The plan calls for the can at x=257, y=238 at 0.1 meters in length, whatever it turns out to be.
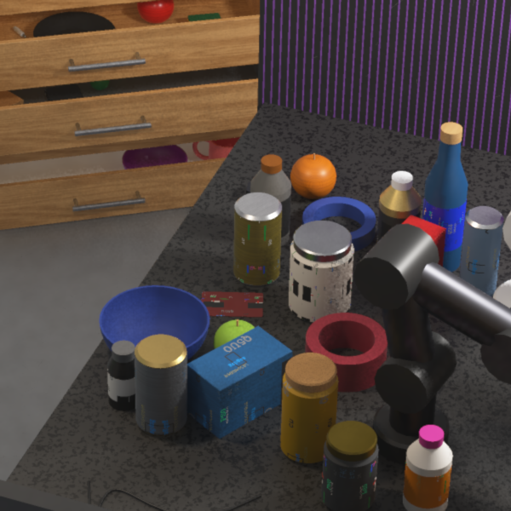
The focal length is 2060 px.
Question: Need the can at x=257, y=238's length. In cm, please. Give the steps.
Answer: Depth ≈ 289.8 cm
Edge pixels: (256, 285), (258, 193)
Apparent size = √((258 - 256)² + (285 - 193)²) = 92 px
Physical size = depth · apparent size / focal length = 289.8 · 92 / 2060 = 12.9 cm
